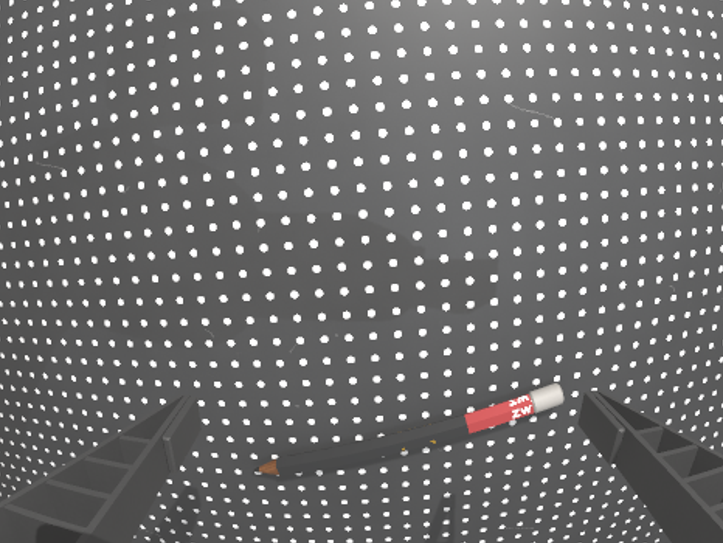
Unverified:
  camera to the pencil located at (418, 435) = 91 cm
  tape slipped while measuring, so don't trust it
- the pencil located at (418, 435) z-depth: 20 cm
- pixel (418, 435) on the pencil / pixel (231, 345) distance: 9.1 cm
